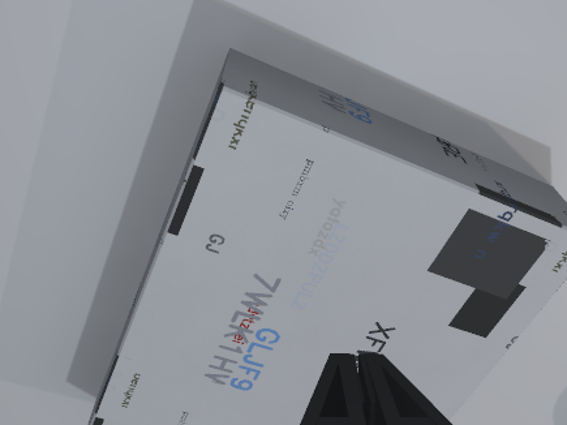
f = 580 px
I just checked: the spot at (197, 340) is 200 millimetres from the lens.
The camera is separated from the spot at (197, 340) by 200 millimetres.
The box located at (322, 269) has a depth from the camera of 185 millimetres.
